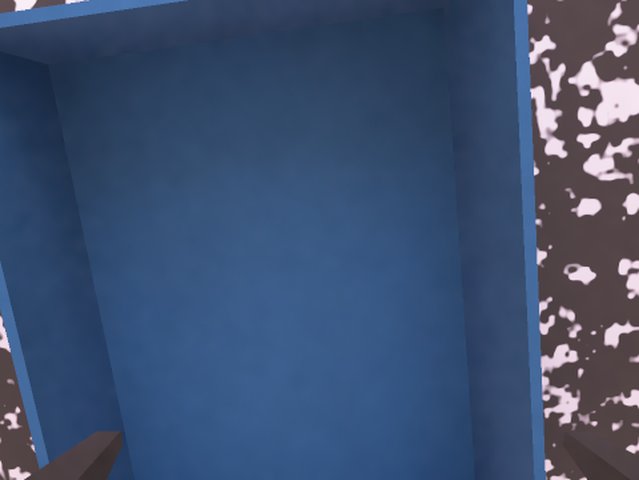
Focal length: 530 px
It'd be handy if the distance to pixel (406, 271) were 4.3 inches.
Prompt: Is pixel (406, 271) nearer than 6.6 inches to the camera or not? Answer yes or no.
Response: No

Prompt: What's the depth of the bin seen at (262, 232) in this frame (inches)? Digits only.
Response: 8.1

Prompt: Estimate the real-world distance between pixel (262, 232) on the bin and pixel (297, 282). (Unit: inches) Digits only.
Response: 1

